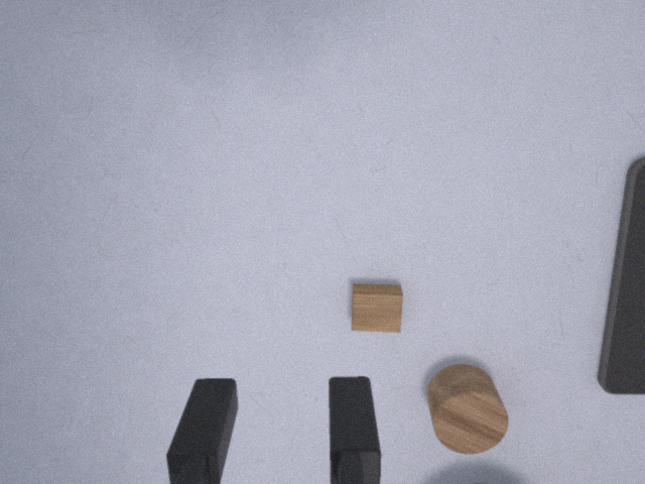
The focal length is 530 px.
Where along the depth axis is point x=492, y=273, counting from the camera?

The distance from the camera to point x=492, y=273 is 32.3 cm.

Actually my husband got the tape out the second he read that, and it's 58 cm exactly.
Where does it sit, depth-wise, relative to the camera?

The depth at point x=492, y=273 is 58 cm.

